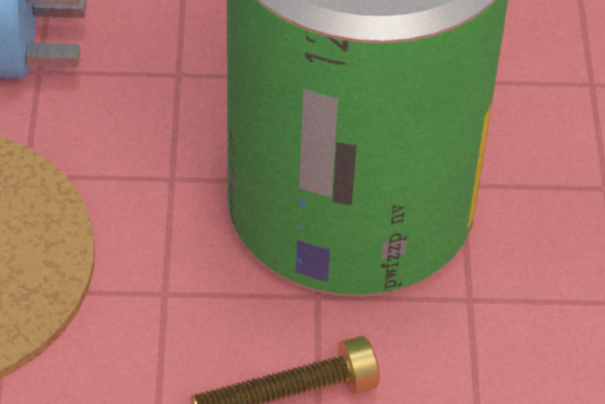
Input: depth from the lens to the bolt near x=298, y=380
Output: around 0.503 meters
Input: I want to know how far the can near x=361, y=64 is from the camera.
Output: around 0.459 meters
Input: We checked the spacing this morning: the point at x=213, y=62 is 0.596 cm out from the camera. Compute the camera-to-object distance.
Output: 0.596 cm can't be right. It looks like about 0.596 meters.
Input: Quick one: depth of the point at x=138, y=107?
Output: around 0.581 meters
